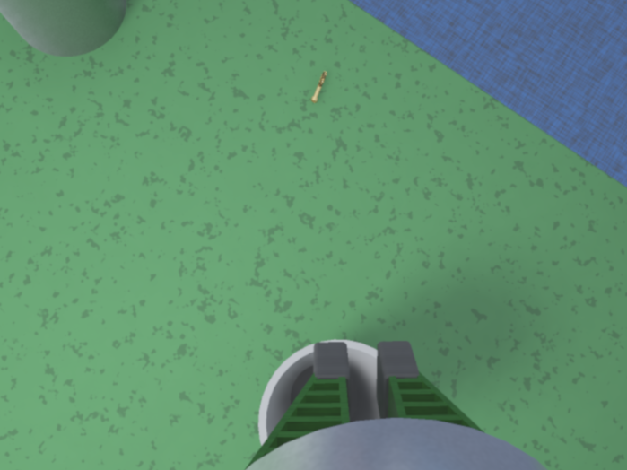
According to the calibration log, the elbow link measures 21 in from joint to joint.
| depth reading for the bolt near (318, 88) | 15 in. |
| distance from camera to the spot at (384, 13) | 52 in. |
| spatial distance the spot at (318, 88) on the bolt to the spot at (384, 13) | 42 in. |
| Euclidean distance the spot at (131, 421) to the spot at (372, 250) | 7 in. |
